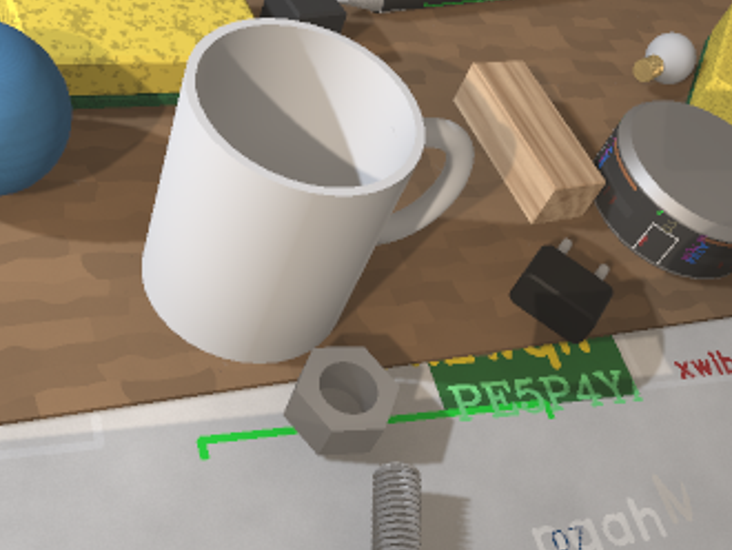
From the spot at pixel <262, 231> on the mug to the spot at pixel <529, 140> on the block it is 17.6 centimeters.
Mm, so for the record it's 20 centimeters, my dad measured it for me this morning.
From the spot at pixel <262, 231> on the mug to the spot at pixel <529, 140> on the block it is 20 centimeters.
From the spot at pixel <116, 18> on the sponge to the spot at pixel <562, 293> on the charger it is 22.8 centimeters.
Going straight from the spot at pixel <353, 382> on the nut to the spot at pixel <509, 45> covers 27.4 centimeters.
